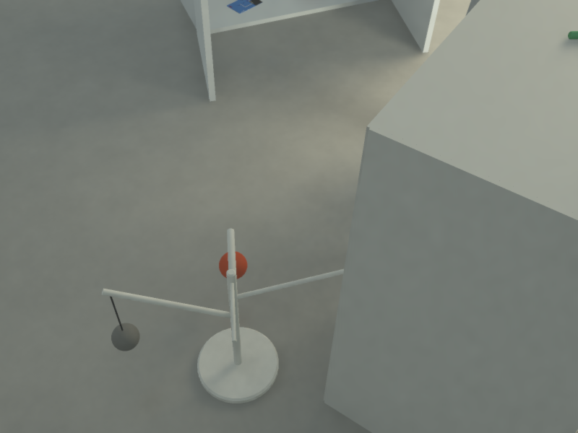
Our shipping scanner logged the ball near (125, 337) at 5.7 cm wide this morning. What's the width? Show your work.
Physical size = 5.7 cm (your figure)
Answer: 5.7 cm
